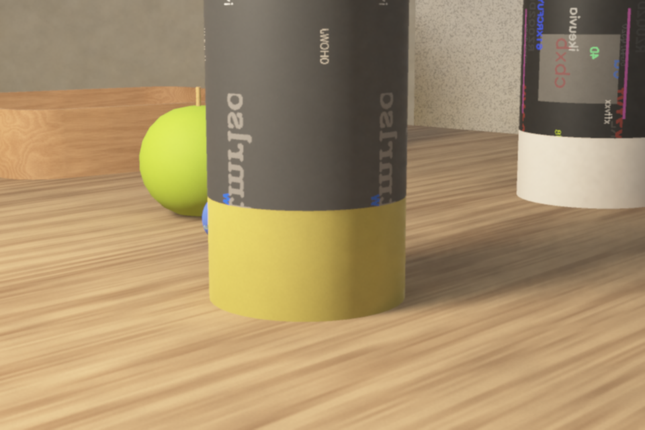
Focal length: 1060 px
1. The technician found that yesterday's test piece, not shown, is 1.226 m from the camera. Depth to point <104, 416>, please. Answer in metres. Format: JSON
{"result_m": 0.288}
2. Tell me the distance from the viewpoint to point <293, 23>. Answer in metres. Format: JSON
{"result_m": 0.36}
